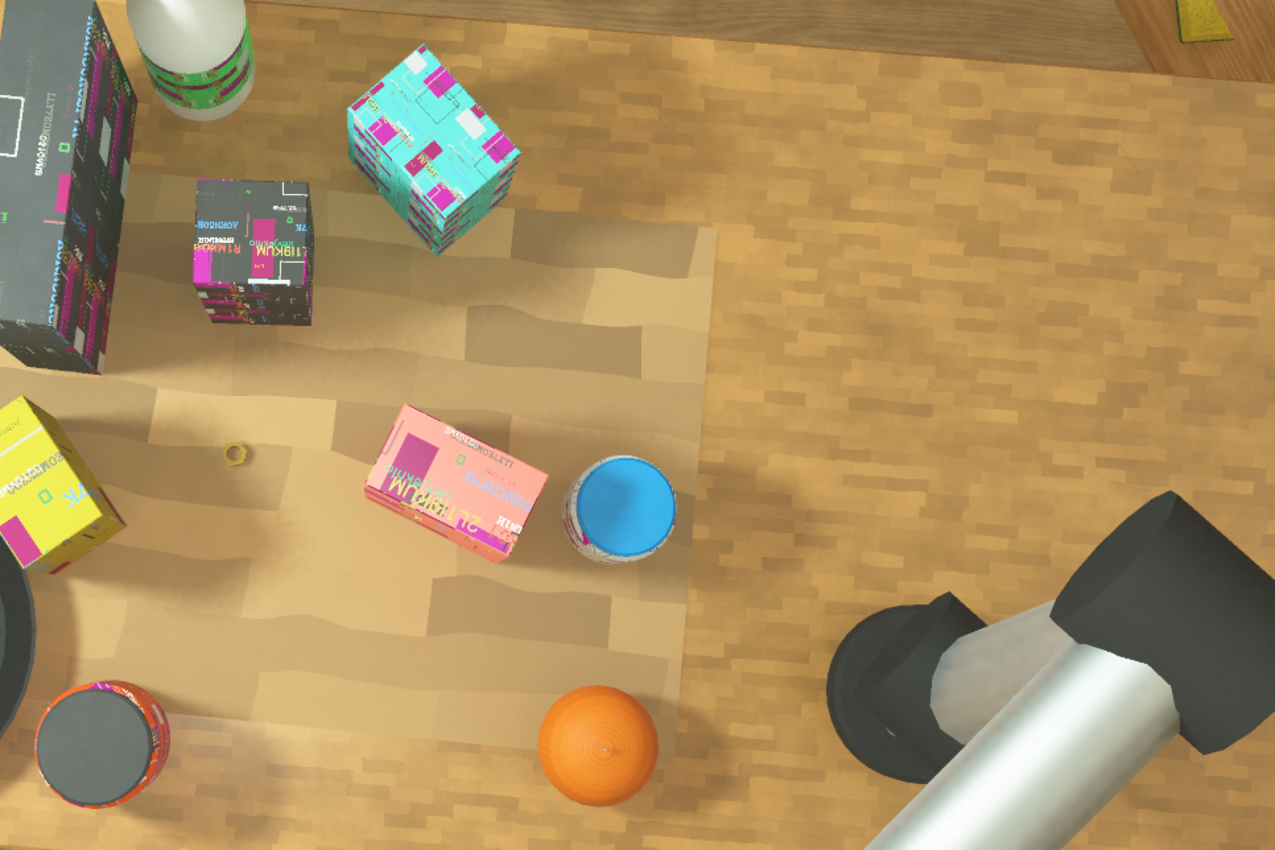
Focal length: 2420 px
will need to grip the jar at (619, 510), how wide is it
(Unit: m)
0.08 meters.
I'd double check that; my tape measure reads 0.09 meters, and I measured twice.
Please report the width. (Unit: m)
0.09 meters.
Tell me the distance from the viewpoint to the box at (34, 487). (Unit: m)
1.8 meters.
